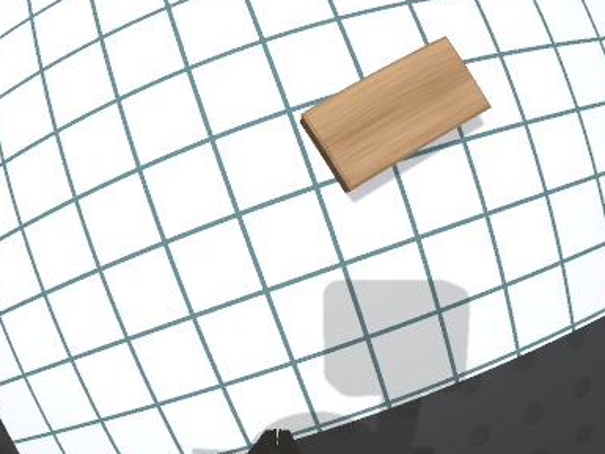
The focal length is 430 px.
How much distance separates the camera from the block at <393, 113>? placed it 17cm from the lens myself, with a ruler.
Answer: 17cm
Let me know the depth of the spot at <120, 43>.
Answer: 18.9cm
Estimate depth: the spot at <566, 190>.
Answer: 19.5cm
